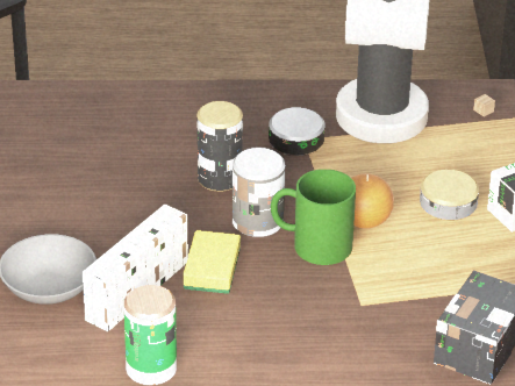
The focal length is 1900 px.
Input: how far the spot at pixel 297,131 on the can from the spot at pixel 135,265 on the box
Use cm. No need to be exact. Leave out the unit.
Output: 42
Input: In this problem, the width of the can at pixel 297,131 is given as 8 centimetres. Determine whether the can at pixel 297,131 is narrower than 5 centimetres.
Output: no
